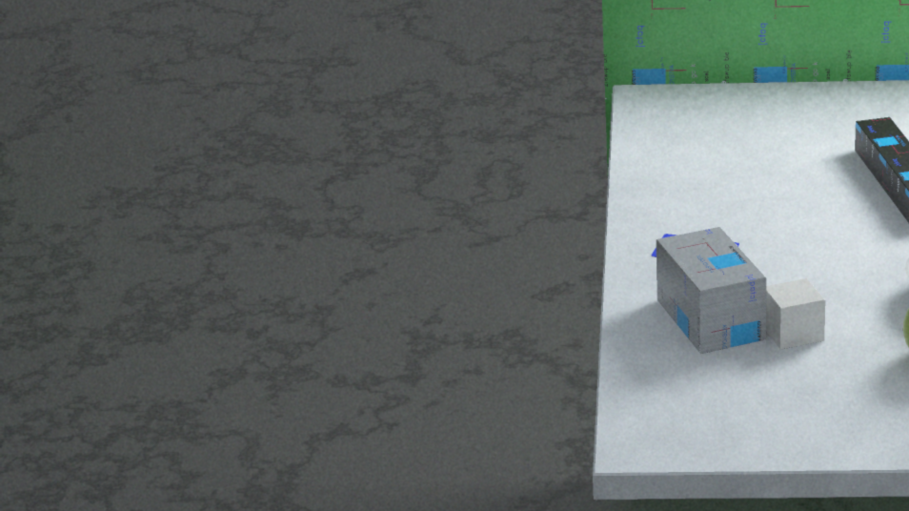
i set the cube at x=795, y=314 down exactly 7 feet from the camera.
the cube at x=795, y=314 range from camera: 7 feet.
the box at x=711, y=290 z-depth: 7 feet.
